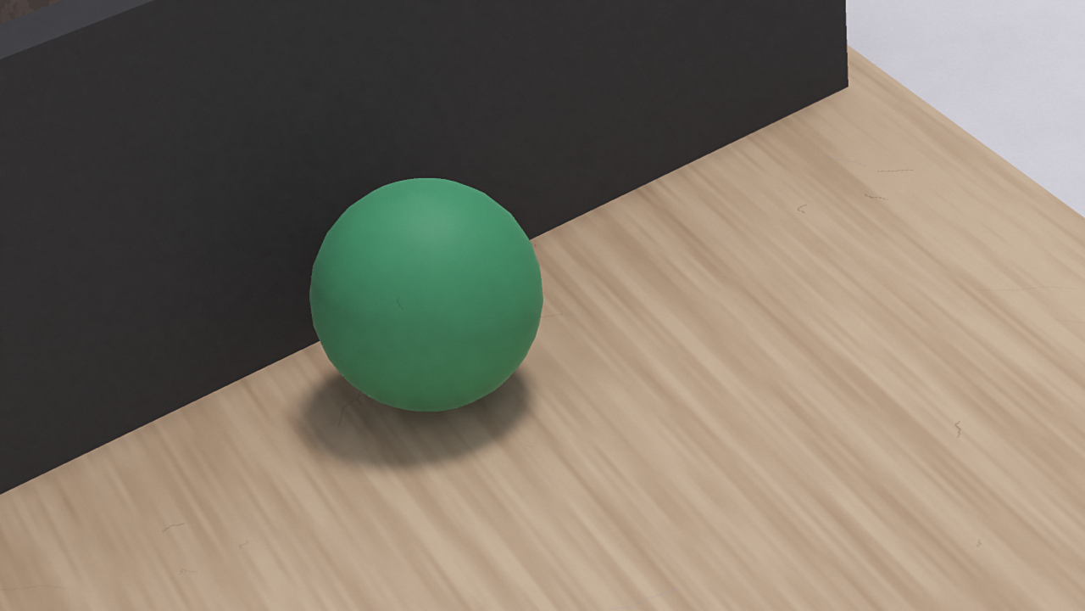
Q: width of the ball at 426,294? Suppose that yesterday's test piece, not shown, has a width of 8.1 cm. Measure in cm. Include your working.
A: Distance from the camera: about 48.0 cm
Edges: (310, 295), (542, 295)
Size in the image = 542 - 310 = 232 px
Focal length: about 2850 px
Real size = distance from the camera * size in the image / focal length = 48.0 * 232 / 2850 = 3.9 cm
